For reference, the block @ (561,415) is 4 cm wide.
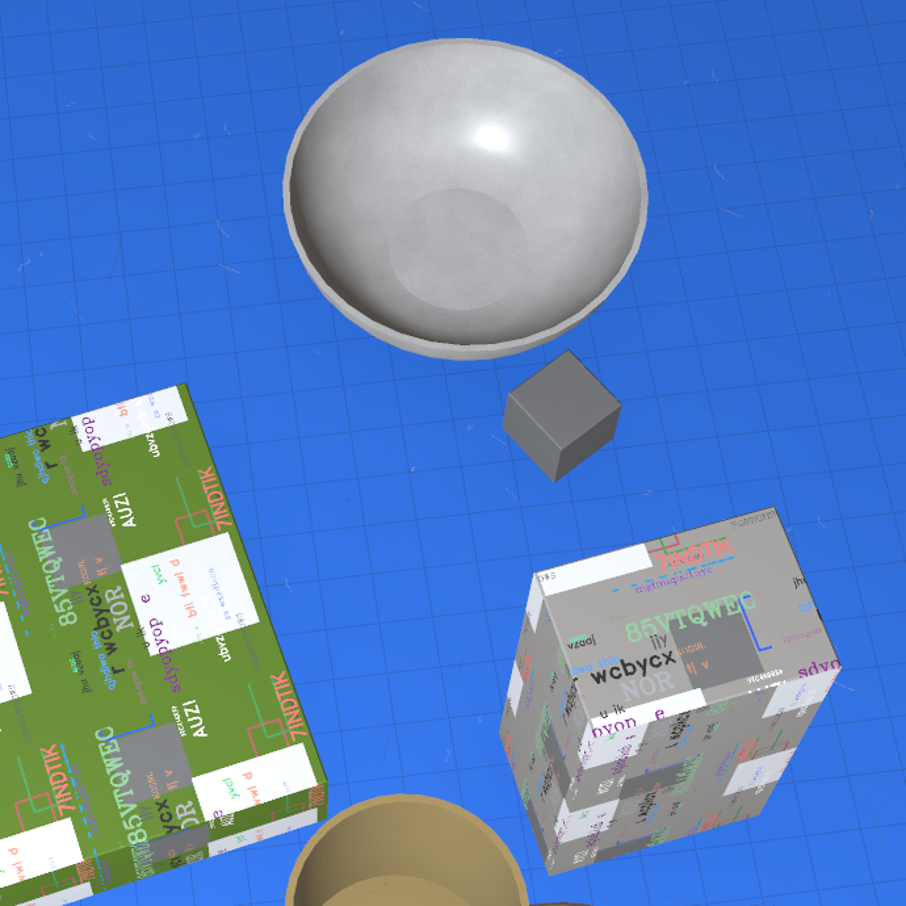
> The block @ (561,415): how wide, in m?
0.04
